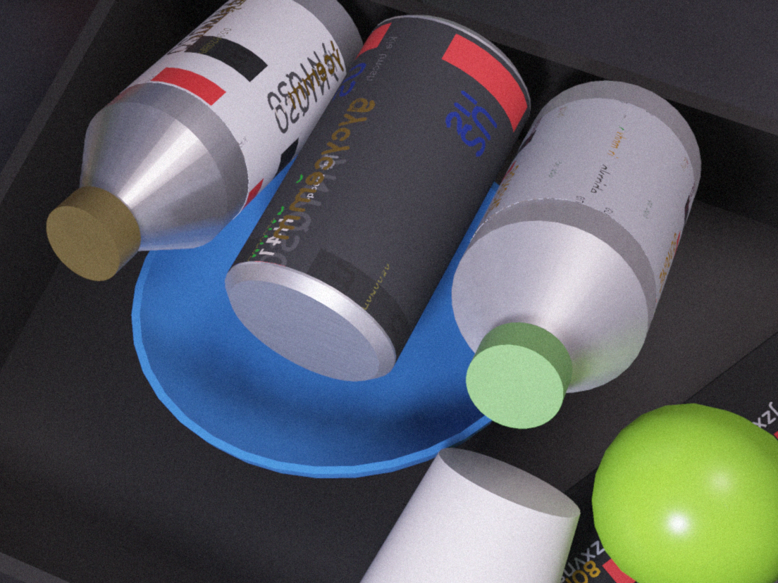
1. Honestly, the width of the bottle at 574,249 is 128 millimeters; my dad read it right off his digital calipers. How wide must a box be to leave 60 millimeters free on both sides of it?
248 millimeters
